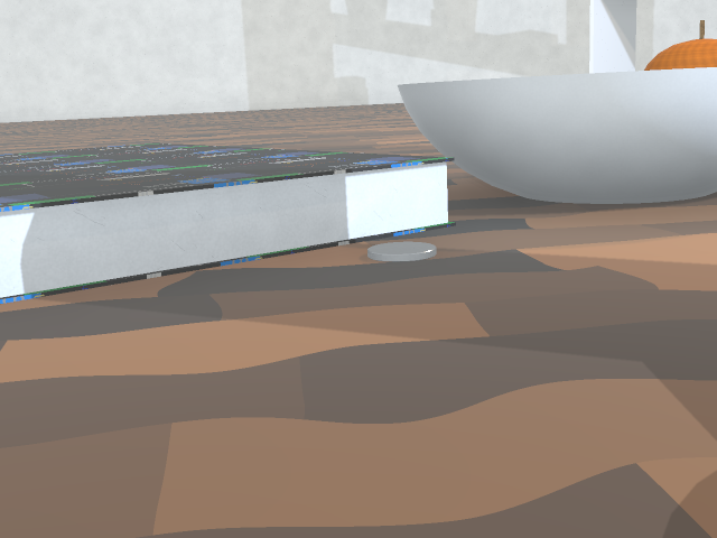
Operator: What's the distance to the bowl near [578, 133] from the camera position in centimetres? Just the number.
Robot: 25.6
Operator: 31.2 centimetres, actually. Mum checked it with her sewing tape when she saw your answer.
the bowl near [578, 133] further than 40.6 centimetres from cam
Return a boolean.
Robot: False
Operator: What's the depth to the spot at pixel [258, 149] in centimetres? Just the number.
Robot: 42.4
